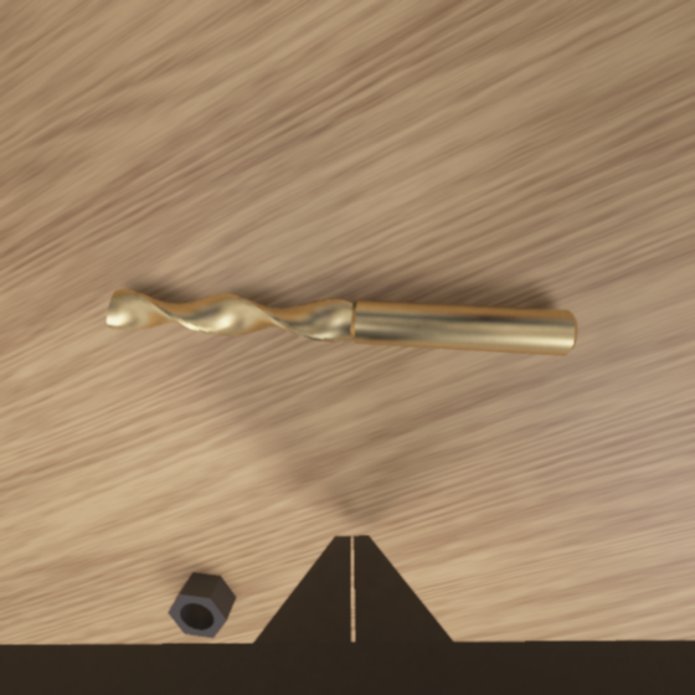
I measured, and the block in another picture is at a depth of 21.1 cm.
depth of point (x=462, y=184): 11.1 cm
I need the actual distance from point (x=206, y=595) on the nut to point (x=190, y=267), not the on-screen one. 11.4 cm
